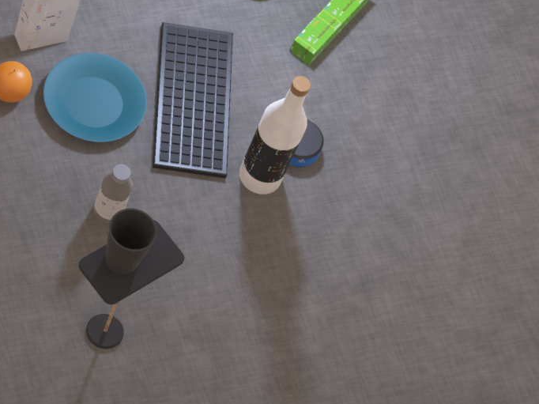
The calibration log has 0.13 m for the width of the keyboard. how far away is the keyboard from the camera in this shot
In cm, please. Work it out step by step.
Real size ≈ 13.0 cm (your figure)
Opposite edges: (156, 98), (229, 102)
Apparent size = sqrt((229 - 156)^2 + (102 - 98)^2) = 73 px
Focal length ≈ 2430 px
Depth = focal length * real size / apparent size = 2430 * 13.0 / 73 = 432.7 cm
